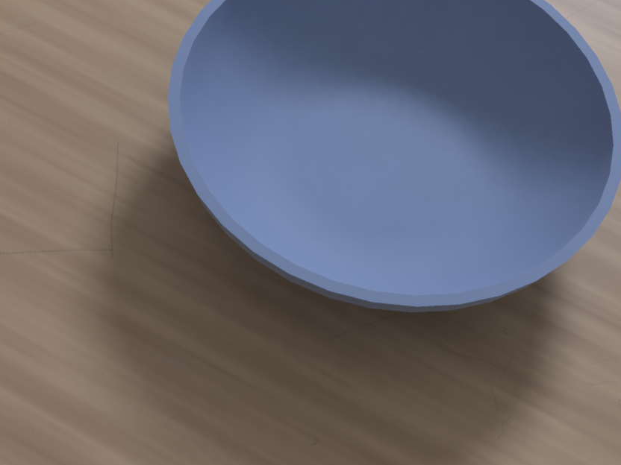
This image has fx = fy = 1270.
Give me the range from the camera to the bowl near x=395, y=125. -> Roughly 35.4 centimetres from the viewpoint.
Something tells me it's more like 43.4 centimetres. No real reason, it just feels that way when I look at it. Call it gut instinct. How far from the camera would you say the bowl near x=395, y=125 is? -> Around 35.4 centimetres.
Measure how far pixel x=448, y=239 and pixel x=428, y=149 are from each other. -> Somewhere around 2.9 centimetres.
